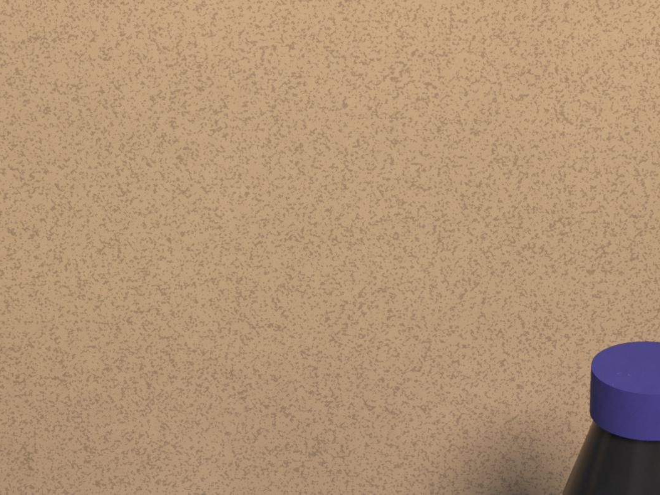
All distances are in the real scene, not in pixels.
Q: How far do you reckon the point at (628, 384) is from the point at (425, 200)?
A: 0.142 m
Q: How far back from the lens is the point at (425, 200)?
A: 0.755 m
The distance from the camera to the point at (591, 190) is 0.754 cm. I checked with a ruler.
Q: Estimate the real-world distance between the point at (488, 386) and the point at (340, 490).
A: 0.059 m
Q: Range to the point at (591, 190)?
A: Roughly 0.754 m. The 0.754 cm figure must have the wrong number or unit.
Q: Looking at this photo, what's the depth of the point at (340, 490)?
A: 0.795 m
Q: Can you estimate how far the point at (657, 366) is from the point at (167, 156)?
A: 0.181 m
